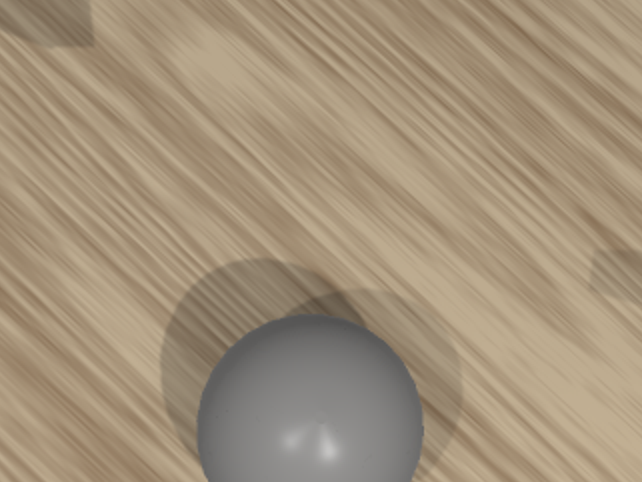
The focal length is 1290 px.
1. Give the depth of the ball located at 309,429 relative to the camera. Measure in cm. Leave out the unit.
35
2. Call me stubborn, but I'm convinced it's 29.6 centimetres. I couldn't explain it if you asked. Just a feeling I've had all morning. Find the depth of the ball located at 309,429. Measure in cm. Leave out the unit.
35
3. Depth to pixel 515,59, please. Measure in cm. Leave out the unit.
45.1
